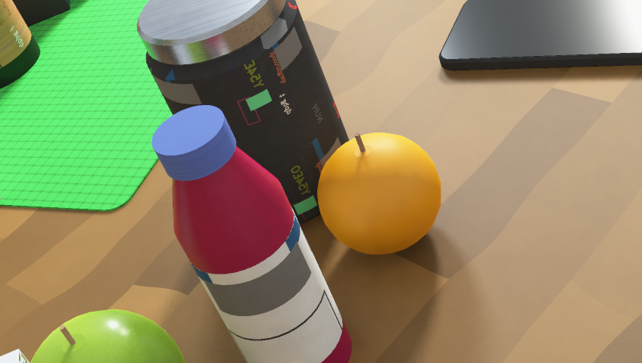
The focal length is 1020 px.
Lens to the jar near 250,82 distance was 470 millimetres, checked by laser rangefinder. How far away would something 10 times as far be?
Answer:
4700 millimetres
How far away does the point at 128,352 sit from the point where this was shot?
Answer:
414 millimetres
